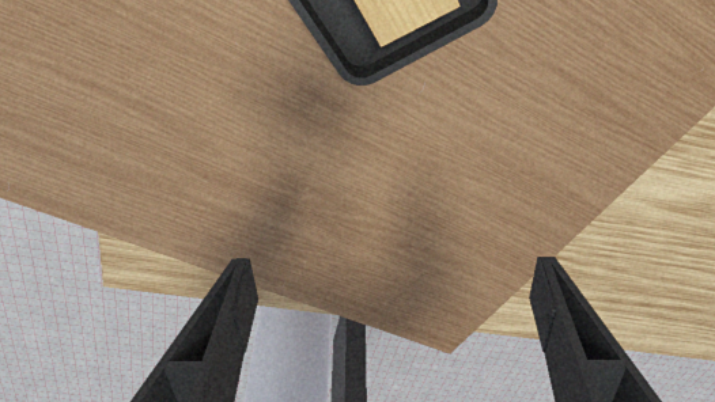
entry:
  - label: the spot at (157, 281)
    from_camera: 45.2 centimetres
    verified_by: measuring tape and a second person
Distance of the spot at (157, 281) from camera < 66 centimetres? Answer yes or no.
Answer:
yes
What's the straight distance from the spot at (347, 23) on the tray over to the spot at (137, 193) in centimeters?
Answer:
18.8 centimetres
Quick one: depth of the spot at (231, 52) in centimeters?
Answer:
32.8 centimetres
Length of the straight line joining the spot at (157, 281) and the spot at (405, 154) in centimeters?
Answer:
22.4 centimetres
